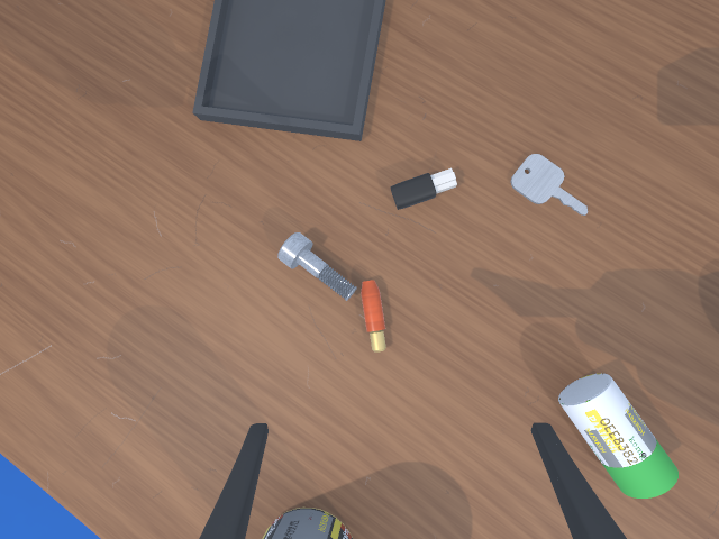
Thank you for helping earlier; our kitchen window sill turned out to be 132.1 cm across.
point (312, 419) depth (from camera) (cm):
26.6
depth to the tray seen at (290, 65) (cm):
28
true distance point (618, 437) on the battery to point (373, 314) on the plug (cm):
15.3
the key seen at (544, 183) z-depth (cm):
25.8
